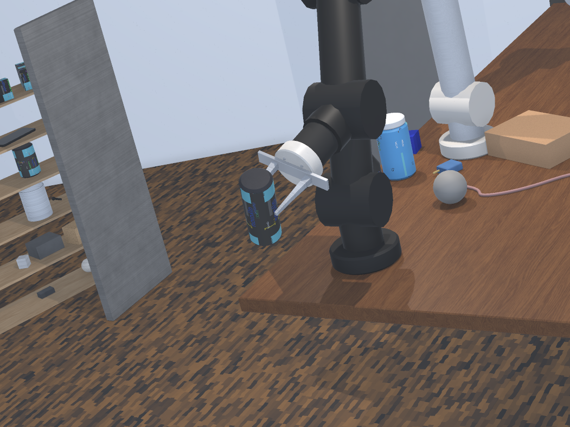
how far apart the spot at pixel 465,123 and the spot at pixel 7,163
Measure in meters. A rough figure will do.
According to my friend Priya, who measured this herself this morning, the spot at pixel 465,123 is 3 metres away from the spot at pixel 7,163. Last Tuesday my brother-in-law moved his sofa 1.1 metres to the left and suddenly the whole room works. 3 metres
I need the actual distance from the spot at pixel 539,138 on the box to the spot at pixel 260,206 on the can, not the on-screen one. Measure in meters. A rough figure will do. 0.7 metres
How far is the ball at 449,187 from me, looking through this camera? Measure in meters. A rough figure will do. 2 metres
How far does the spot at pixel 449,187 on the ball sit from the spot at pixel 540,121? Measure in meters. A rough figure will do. 0.3 metres
